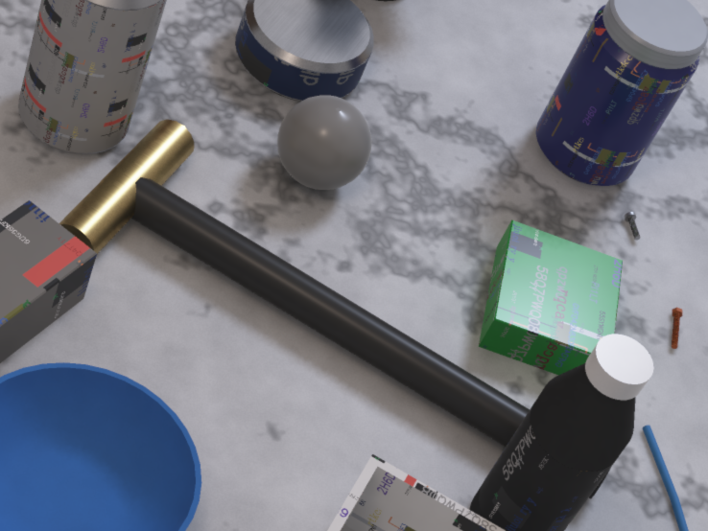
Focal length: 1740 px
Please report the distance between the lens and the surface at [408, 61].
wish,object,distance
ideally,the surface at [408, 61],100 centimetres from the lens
116.1 centimetres
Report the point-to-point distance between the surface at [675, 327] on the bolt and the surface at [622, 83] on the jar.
15.4 centimetres
